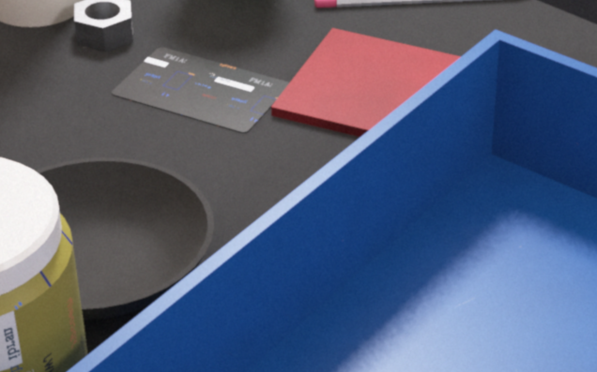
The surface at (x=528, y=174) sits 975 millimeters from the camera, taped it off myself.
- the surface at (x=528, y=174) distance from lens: 975 millimeters
